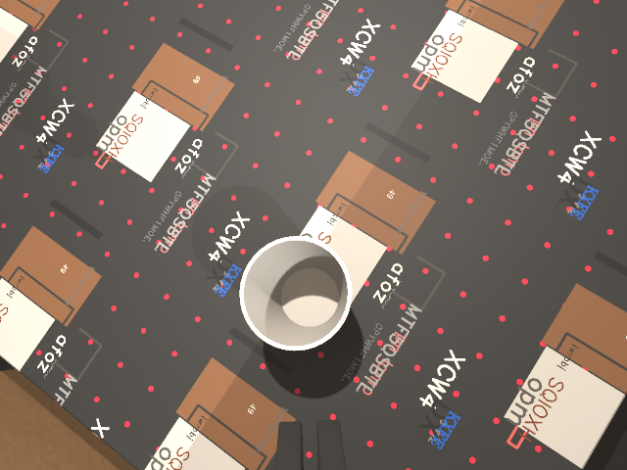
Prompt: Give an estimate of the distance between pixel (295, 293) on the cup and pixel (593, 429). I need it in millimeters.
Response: 256 mm

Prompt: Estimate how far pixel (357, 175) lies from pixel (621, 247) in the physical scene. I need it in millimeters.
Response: 225 mm

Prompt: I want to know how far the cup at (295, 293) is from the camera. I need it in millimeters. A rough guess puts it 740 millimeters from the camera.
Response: 413 mm

